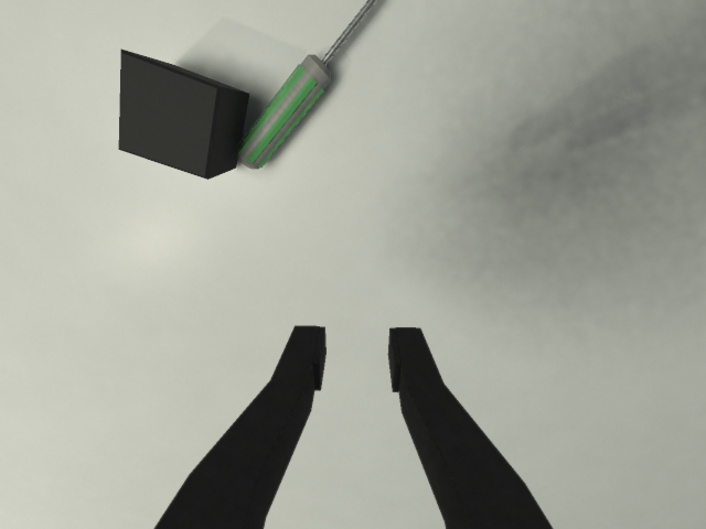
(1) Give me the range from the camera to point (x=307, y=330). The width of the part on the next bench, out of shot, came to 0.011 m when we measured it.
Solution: Approx. 0.109 m
